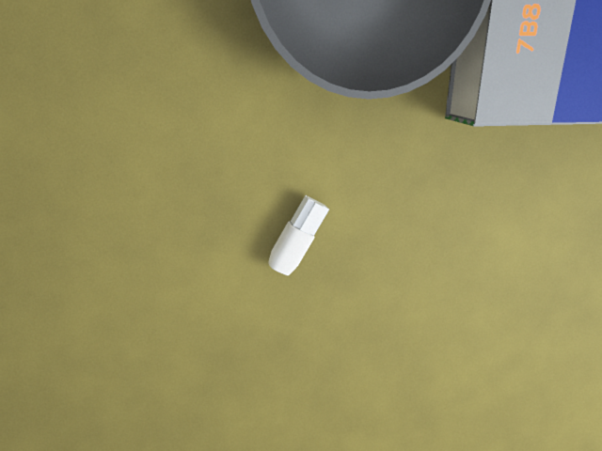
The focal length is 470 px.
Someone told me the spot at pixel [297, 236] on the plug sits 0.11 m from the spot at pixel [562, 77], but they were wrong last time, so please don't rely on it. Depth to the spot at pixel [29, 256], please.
Somewhere near 0.211 m.
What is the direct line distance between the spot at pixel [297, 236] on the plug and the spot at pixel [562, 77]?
Roughly 0.138 m in a straight line.
